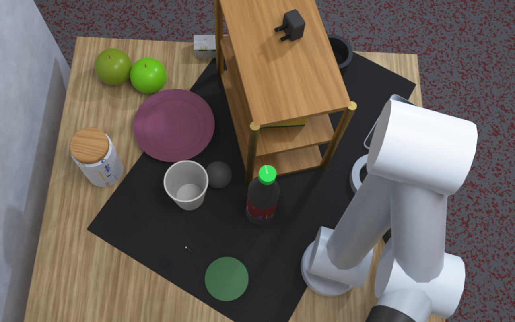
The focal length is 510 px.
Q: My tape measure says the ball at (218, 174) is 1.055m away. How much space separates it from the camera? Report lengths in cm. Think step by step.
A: Depth = 105.5 cm (as stated)
There's nothing to calculate: the depth is 105.5 cm.
